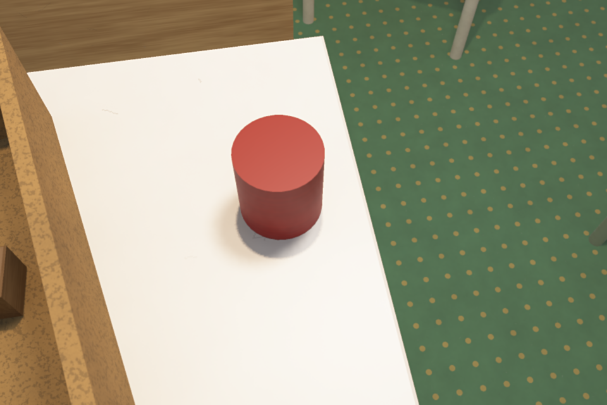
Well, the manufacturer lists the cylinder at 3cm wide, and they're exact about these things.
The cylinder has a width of 3cm.
